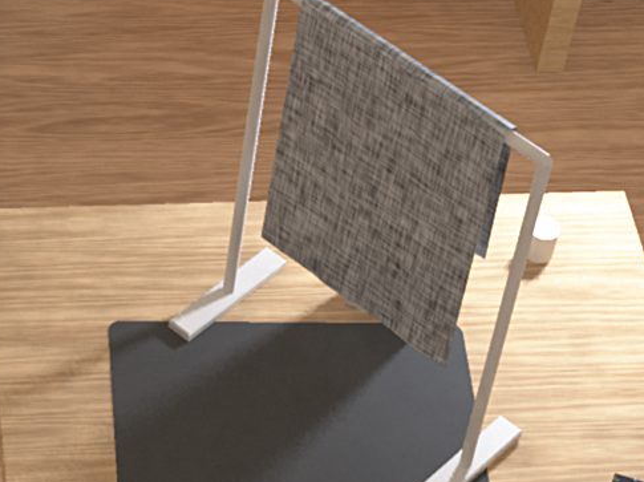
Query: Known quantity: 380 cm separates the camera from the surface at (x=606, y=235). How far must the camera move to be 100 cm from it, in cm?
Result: That would be 280 cm.
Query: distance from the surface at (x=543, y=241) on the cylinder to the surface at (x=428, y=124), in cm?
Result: Straight line: 62 cm.
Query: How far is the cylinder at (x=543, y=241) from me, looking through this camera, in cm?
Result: Depth: 371 cm.
